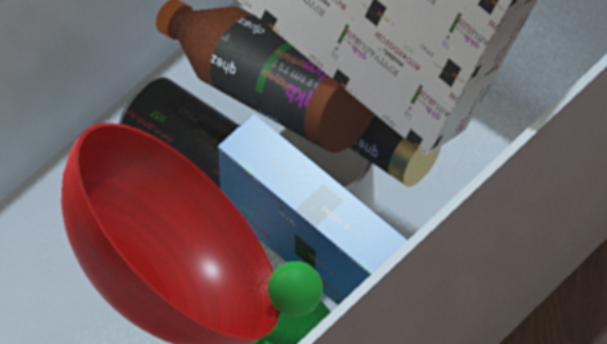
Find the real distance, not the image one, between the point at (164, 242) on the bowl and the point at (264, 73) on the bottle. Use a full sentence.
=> The distance from the point at (164, 242) on the bowl to the point at (264, 73) on the bottle is 0.16 metres.
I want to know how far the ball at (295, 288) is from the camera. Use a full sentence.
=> Relative to the camera, the ball at (295, 288) sits at a depth of 2.51 metres.
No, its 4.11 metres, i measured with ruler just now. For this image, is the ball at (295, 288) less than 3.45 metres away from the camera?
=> no
